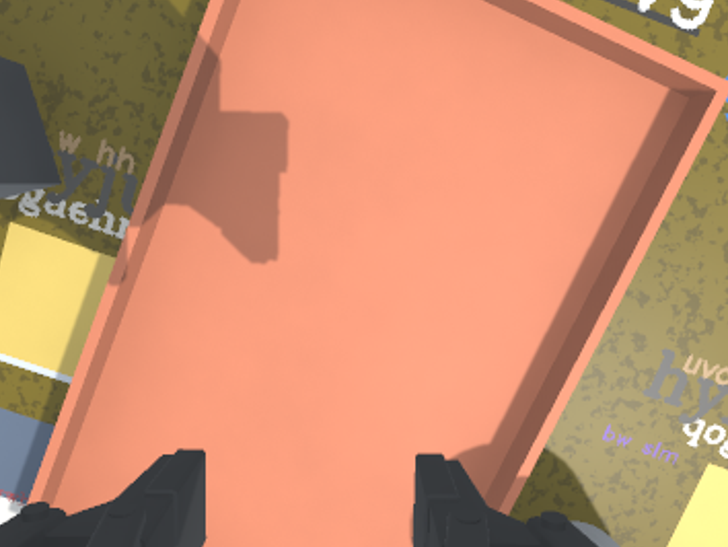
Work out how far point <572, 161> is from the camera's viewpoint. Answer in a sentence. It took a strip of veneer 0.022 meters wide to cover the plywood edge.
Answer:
I'd estimate 0.249 meters.
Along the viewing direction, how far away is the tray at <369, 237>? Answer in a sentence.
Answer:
It's roughly 0.253 meters from the lens.
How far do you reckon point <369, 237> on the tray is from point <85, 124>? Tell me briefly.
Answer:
About 0.126 meters apart.
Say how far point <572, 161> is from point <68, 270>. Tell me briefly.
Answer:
approx 0.217 meters
